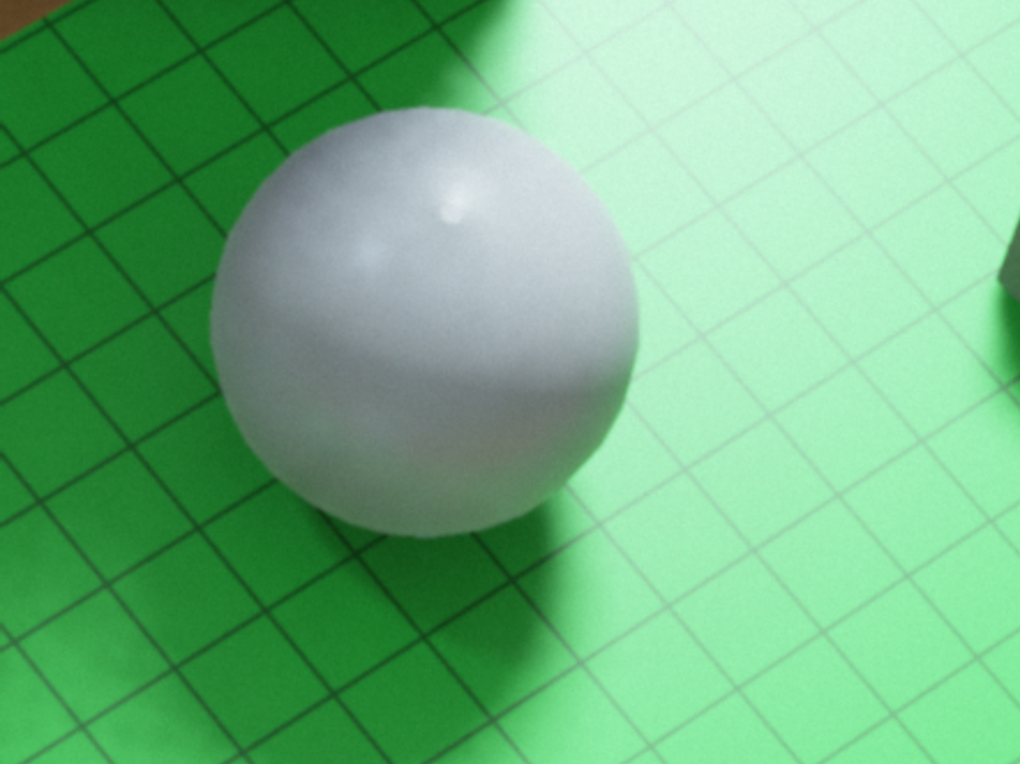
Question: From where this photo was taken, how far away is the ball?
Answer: 1.019 metres

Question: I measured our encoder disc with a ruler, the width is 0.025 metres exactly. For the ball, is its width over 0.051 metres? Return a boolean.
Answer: true

